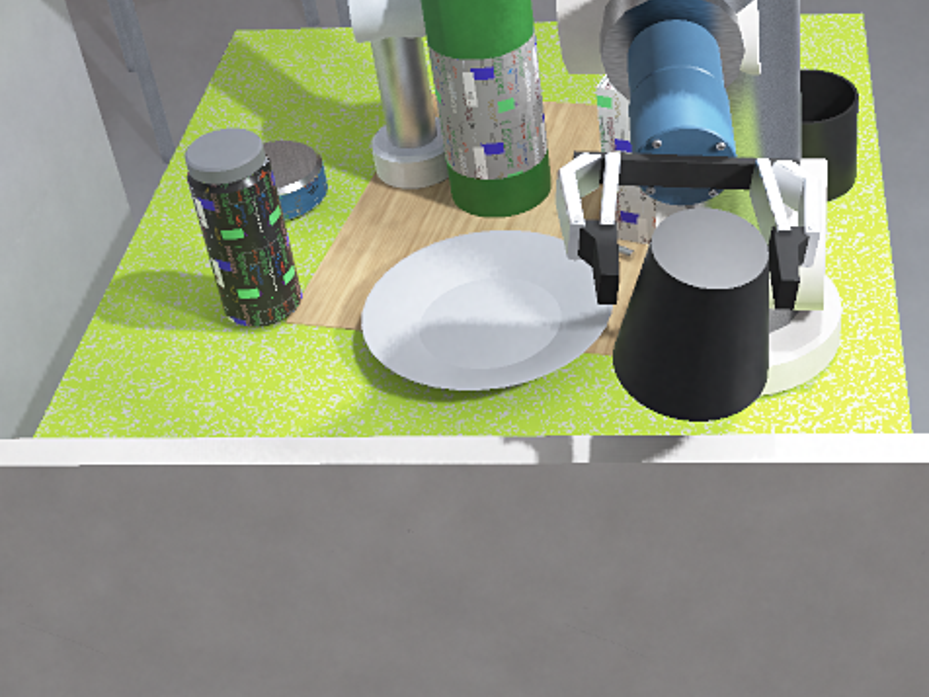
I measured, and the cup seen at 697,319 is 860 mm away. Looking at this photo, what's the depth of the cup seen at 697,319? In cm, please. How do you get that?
Distance ≈ 86.0 cm (as stated)
So the depth is 86.0 cm.
